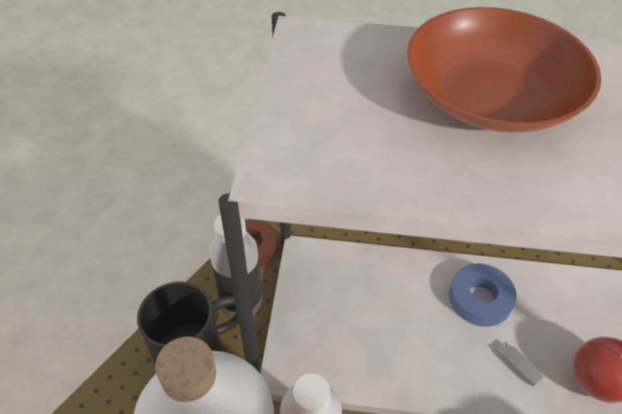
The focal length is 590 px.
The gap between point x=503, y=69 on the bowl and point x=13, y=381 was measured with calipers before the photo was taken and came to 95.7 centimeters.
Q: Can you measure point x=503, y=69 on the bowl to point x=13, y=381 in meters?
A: The direct distance between point x=503, y=69 on the bowl and point x=13, y=381 works out to 0.957 m.
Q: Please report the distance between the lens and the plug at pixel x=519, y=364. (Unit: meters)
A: The range from the camera to the plug at pixel x=519, y=364 is 0.471 m.
